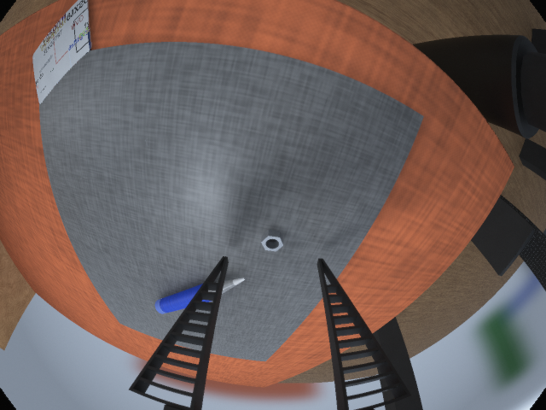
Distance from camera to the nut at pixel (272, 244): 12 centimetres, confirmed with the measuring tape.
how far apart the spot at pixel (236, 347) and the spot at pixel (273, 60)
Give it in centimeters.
Straight line: 30.2 centimetres.
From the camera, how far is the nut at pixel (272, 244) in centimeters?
The answer is 12 centimetres.
